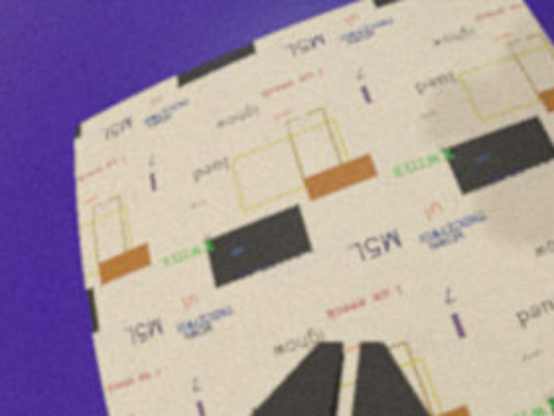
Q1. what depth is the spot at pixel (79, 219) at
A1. 0.212 meters.

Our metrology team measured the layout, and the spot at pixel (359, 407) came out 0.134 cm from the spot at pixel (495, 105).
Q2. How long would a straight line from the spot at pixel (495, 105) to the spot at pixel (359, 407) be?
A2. I think there's been a mix-up: it looks like 0.134 meters, not 0.134 cm.

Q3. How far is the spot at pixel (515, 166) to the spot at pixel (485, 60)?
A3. 0.047 meters.

